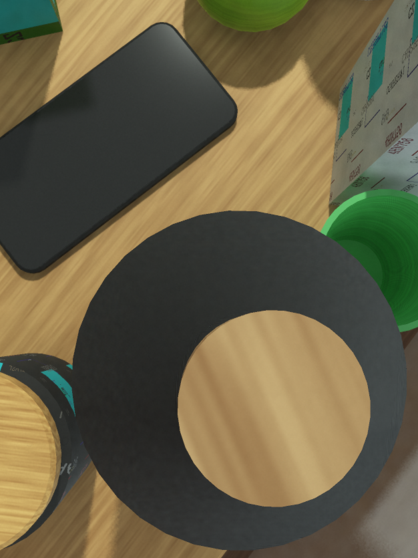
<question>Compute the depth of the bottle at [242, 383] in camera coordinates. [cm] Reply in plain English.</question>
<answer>Looks like 11.4 cm.</answer>
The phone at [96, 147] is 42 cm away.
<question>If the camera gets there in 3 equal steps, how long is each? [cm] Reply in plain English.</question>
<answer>That comes to 14 cm.</answer>
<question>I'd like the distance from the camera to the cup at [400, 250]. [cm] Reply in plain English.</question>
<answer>The camera is 39.2 cm from the cup at [400, 250].</answer>
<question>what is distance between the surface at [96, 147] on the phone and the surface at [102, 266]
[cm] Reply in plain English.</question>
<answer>6.9 cm</answer>
